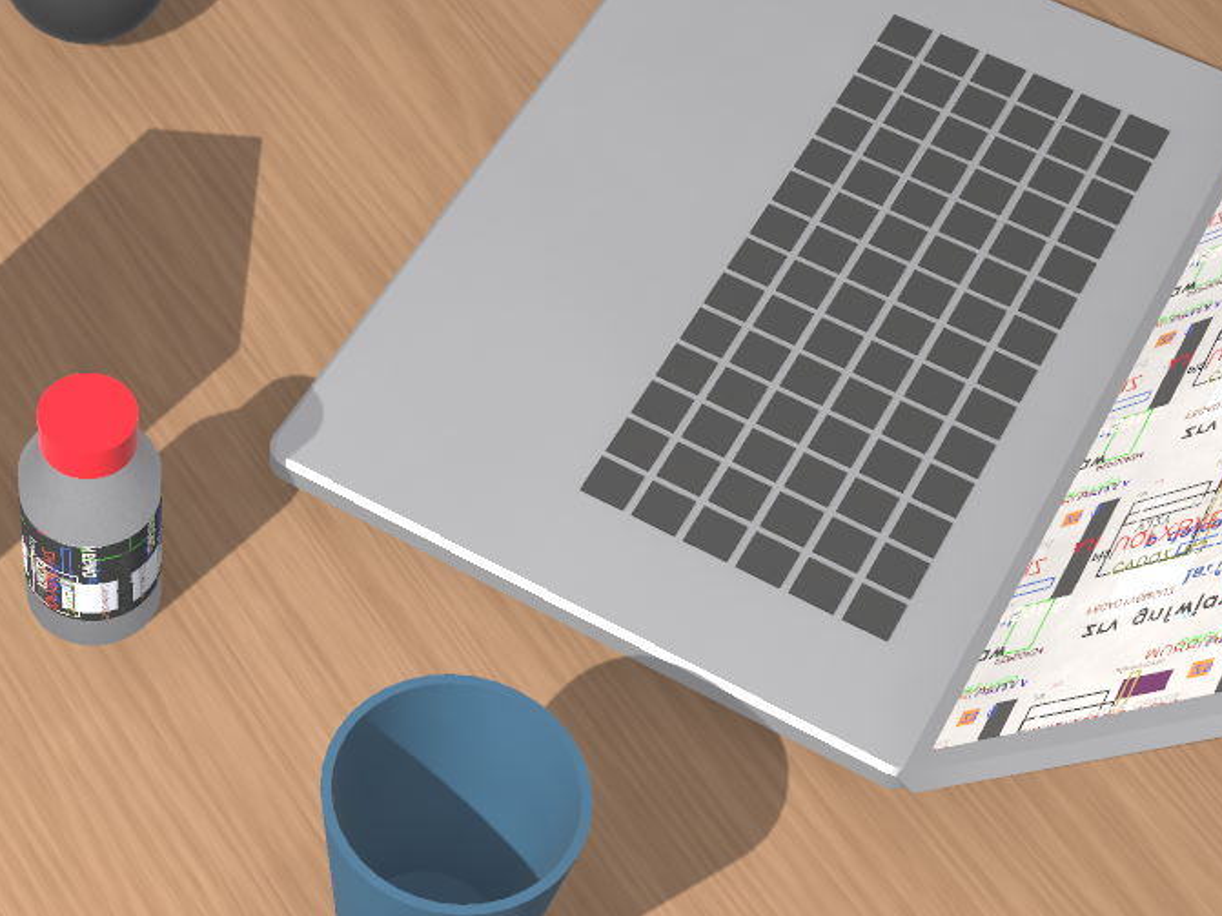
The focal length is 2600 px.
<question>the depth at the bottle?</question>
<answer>30.8 inches</answer>
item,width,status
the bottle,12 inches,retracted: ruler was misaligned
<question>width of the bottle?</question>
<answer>1.7 inches</answer>
